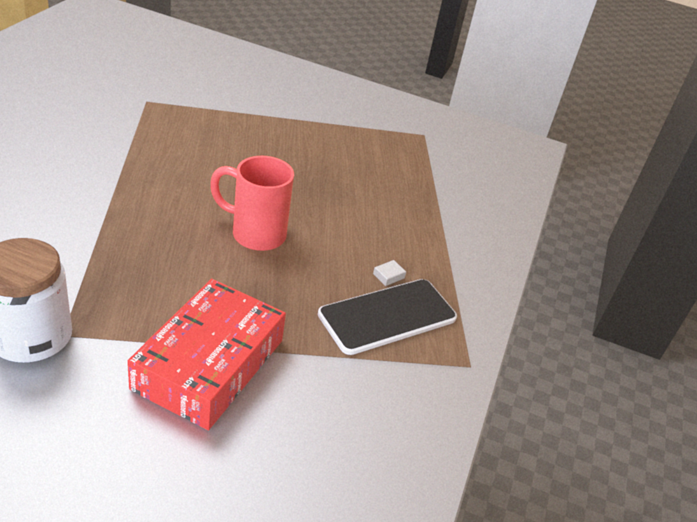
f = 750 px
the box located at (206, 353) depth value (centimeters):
73.3
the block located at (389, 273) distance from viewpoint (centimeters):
91.4
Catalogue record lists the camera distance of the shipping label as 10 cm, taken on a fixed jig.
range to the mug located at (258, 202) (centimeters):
88.2
